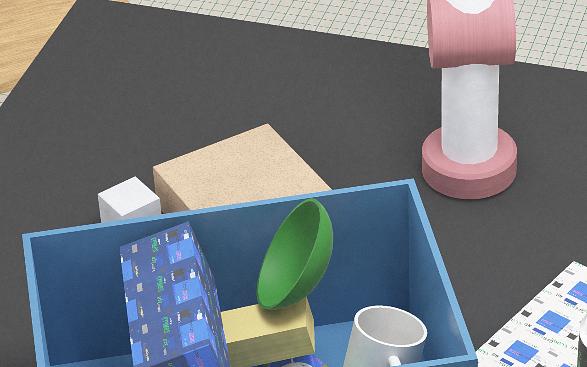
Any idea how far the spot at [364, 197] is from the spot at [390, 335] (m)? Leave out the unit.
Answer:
0.14
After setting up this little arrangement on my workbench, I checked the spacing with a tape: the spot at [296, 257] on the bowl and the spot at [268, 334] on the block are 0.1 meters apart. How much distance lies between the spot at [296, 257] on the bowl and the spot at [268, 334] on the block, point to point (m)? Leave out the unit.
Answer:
0.1
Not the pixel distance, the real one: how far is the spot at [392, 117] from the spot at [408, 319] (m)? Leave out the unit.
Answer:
0.47
